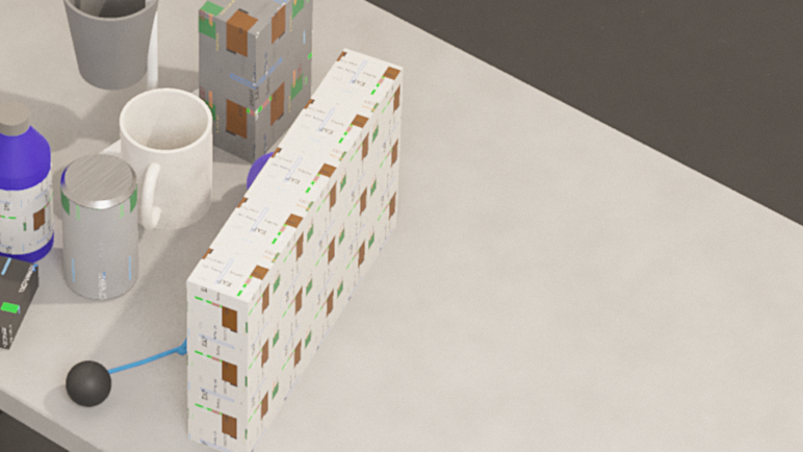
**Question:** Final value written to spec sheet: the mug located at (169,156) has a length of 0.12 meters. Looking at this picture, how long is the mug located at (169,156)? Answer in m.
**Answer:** 0.12 meters

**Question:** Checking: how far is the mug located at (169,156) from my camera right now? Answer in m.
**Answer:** 3.41 meters

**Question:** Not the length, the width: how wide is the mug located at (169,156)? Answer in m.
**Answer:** 0.08 meters

